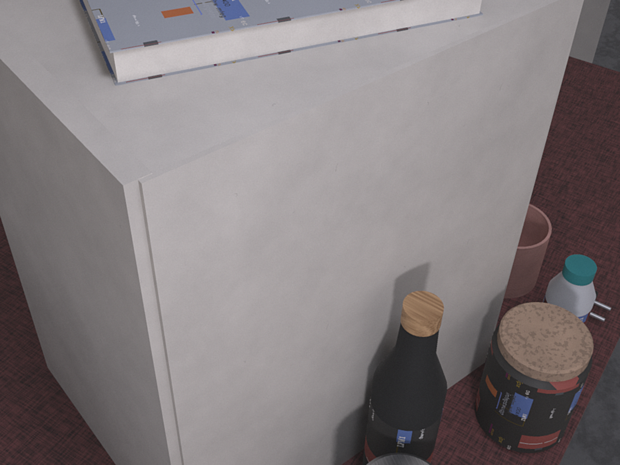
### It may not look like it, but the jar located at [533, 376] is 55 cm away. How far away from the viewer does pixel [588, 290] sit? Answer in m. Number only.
0.623

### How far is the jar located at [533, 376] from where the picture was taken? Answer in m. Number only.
0.55

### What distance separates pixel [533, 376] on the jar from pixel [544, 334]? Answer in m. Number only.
0.033

